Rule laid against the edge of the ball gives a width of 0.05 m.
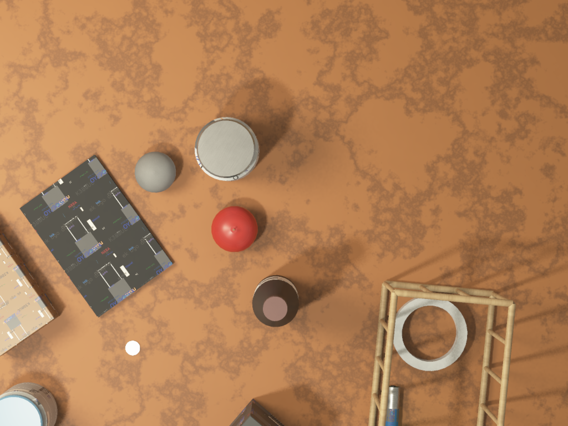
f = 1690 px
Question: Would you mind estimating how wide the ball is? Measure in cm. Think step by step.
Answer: Actual size ≈ 5.0 cm (your figure)
So the width is 5.0 cm.
